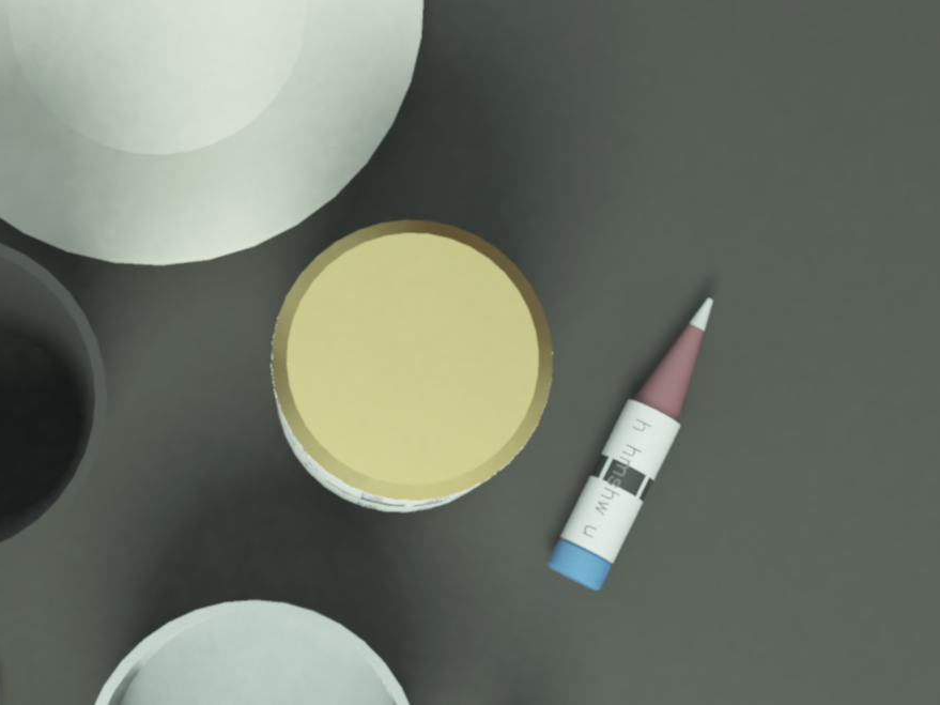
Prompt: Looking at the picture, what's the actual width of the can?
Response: 0.075 metres

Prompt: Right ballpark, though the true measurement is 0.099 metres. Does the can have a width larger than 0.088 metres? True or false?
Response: True

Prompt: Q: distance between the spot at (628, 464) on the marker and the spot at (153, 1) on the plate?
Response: 0.265 metres

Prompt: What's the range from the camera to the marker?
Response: 1.093 metres

